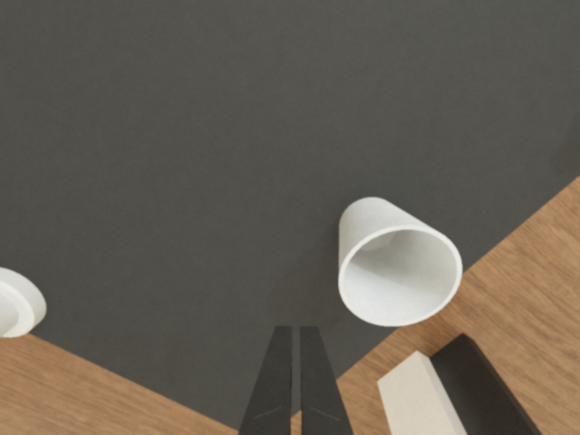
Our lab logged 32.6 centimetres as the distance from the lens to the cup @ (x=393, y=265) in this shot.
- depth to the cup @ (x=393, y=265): 32.6 centimetres
